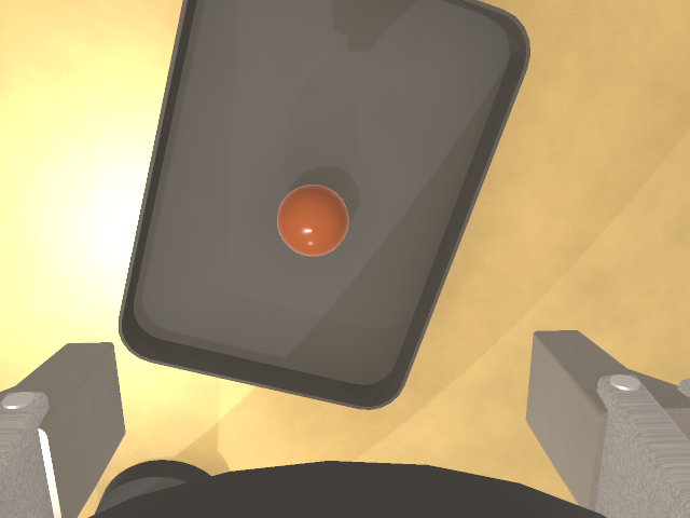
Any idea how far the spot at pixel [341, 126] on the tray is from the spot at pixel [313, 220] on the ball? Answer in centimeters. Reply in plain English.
About 6.1 cm apart.

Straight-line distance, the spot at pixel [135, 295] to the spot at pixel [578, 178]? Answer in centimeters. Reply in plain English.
The distance is about 27.6 cm.

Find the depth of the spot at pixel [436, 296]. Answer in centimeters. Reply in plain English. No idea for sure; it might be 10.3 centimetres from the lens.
Its depth is about 34.4 cm.

